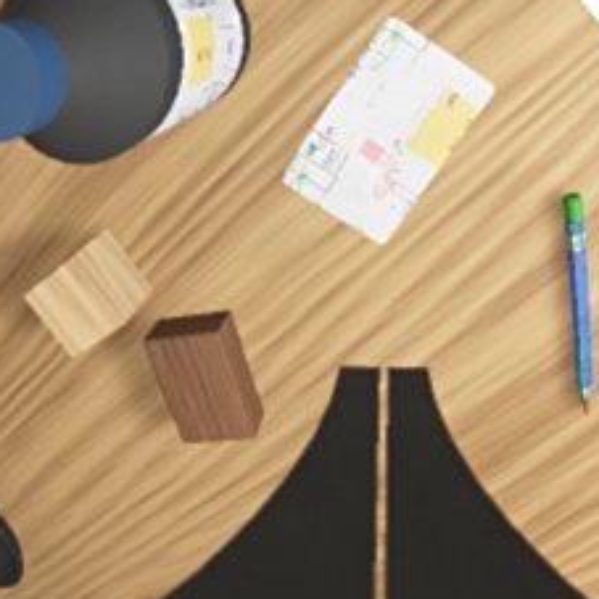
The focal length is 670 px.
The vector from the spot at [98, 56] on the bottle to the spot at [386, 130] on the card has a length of 14 cm.
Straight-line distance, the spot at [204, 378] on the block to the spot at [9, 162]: 14 cm.
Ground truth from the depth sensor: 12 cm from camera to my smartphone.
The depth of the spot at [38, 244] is 33 cm.
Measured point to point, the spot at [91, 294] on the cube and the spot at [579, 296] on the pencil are 22 cm apart.
